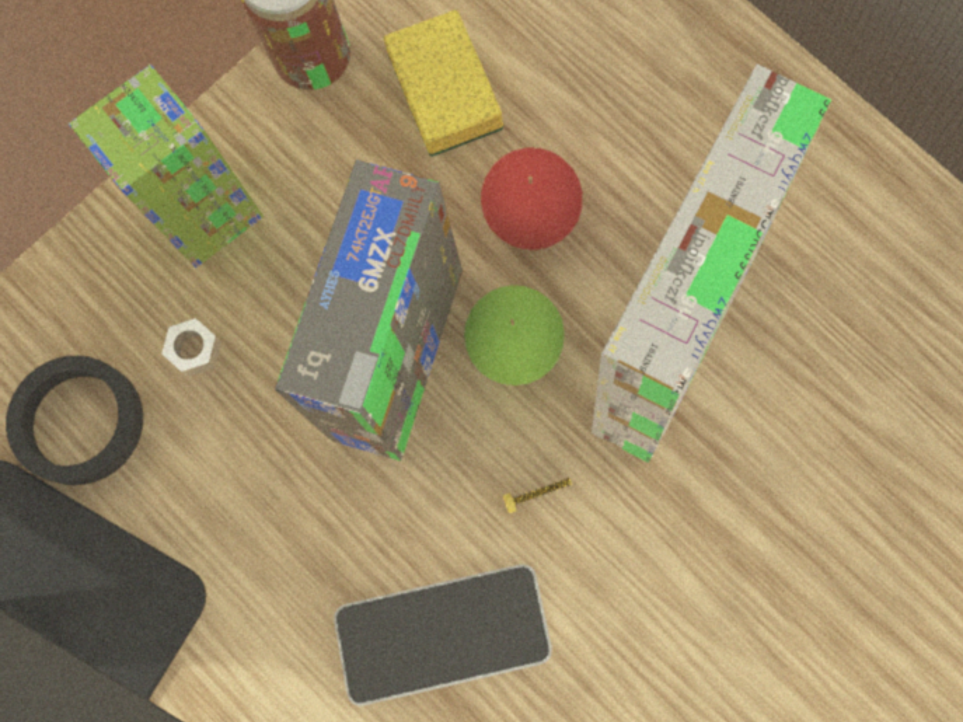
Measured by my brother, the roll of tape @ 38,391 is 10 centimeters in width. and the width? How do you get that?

Actual size = 10.0 cm, as given
Answer: 10.0 cm
